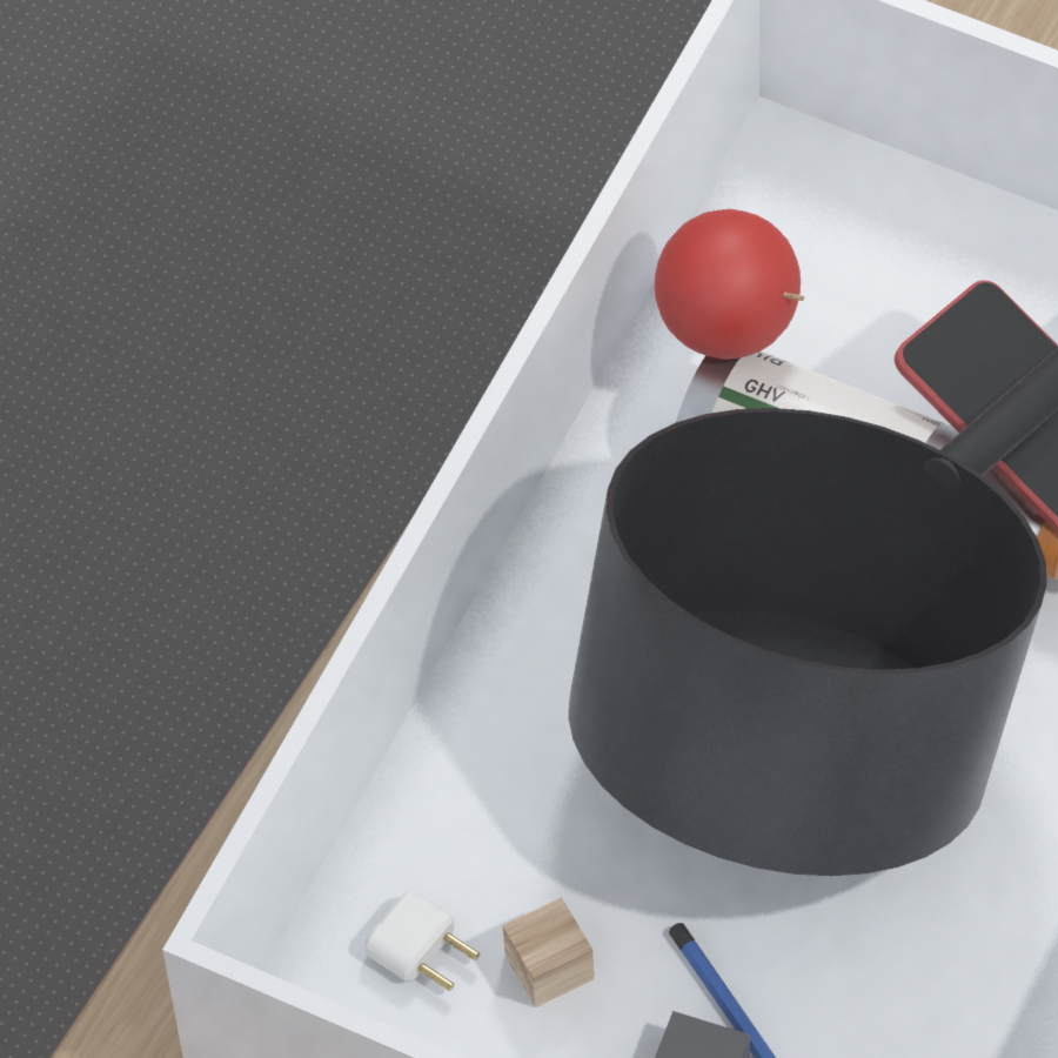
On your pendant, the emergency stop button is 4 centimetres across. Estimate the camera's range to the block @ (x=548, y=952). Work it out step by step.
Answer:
Real size ≈ 3.5 cm
Opposite edges: (514, 969), (584, 934)
Size in the image = sqrt((584 - 514)^2 + (969 - 934)^2) = 78 px
Focal length ≈ 5890 px
Depth = focal length * real size / size in the image = 5890 * 3.5 / 78 = 264.3 cm
